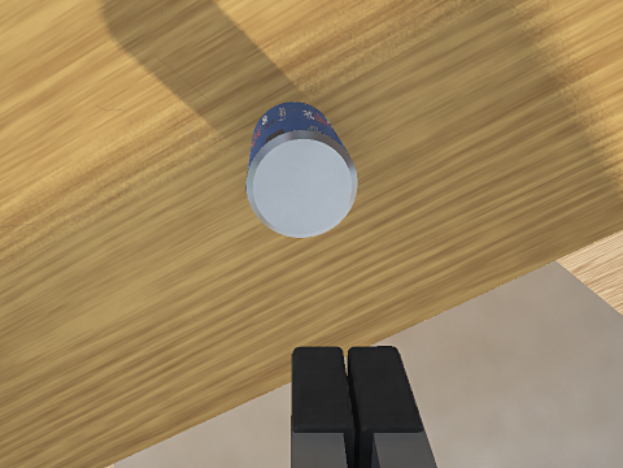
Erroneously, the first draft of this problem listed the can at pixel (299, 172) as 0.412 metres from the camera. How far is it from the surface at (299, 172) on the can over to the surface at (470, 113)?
0.189 metres

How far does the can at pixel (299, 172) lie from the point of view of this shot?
0.29 metres

